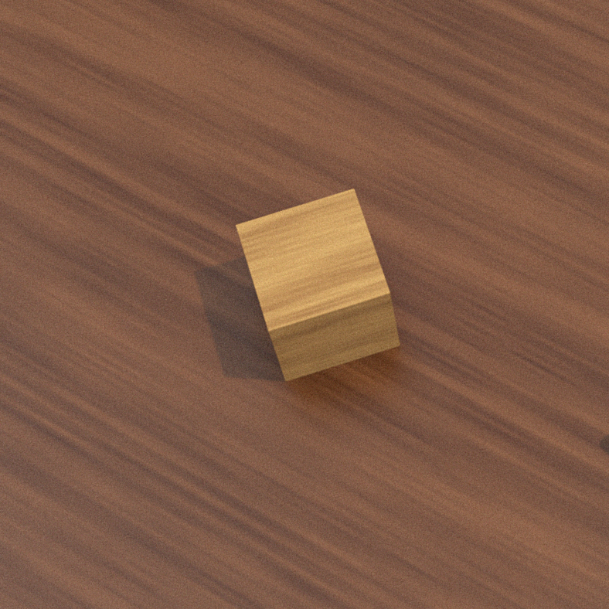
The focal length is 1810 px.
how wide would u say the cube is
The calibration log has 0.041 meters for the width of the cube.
0.041 meters
